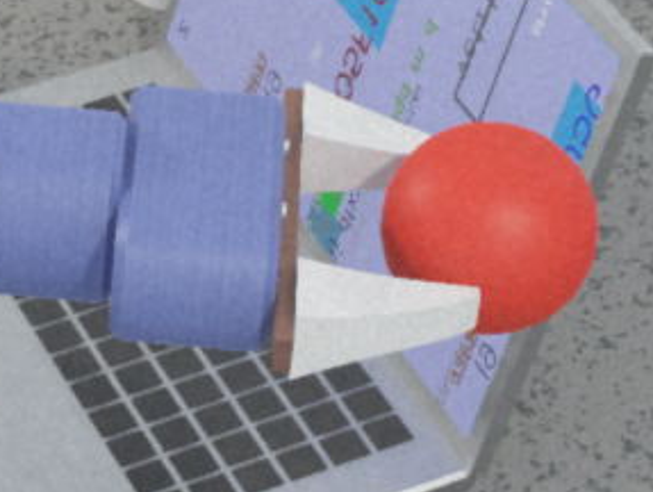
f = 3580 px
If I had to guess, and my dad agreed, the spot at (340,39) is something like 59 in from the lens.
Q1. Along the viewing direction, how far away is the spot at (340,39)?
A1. Around 58.8 in

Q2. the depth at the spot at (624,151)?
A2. Around 62.2 in

